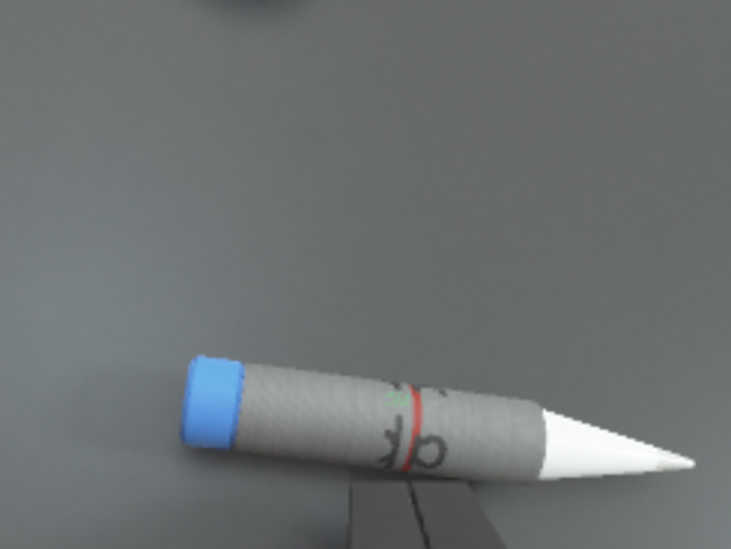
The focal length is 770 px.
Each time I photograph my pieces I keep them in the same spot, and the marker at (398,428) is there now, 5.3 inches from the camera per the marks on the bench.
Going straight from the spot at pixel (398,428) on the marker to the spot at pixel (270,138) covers 2.9 inches.
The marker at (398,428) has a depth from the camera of 5.3 inches.
